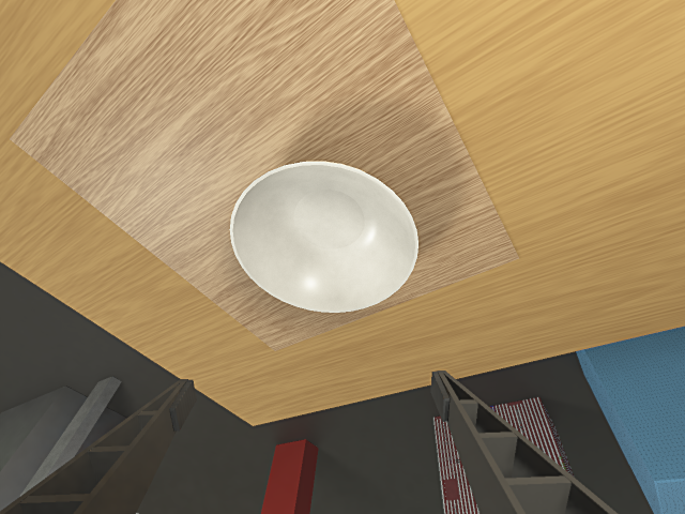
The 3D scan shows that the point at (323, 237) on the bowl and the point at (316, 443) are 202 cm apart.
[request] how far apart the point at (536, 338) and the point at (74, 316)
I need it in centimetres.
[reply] 168.6 cm
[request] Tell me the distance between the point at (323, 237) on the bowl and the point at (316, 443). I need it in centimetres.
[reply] 202 cm
